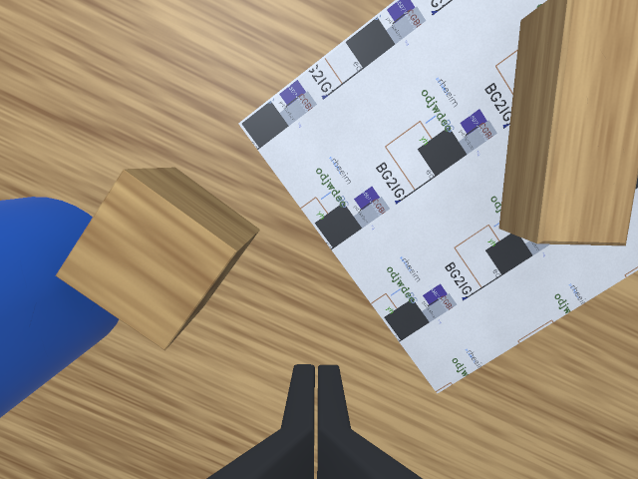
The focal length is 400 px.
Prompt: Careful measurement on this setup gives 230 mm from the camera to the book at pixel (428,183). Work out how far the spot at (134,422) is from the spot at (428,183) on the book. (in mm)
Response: 272 mm

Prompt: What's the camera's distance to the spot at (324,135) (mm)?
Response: 227 mm

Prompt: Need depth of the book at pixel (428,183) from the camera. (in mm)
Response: 230 mm

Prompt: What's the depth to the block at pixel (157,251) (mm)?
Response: 204 mm

